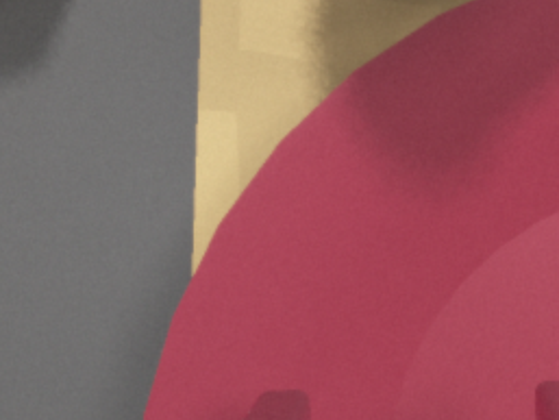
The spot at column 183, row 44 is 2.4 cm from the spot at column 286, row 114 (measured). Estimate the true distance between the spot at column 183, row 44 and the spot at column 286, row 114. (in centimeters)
2.4

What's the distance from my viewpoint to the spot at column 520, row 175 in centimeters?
17.7

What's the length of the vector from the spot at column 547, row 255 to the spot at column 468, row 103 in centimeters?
3.6

